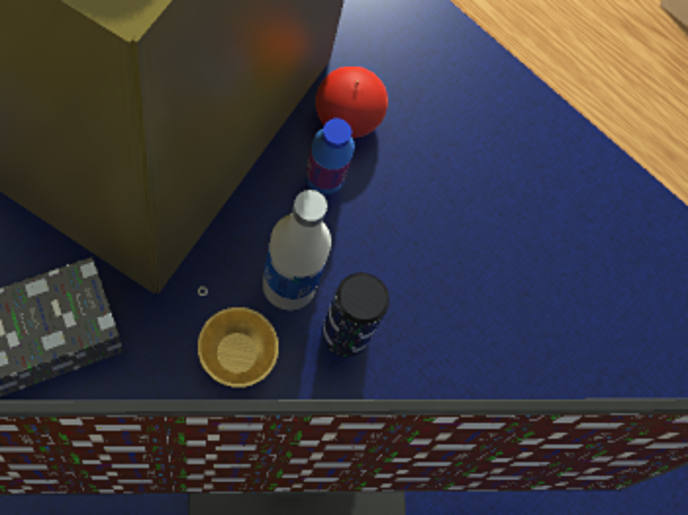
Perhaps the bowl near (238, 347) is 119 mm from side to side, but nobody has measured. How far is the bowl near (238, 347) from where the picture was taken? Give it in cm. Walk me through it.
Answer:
Real span ≈ 8.3 cm
Edge pixels: (198, 347), (277, 347)
Span in the image = 277 - 198 = 79 px
Focal length ≈ 1060 px
Depth = focal length * real span / span in the image = 1060 * 8.3 / 79 = 111.4 cm
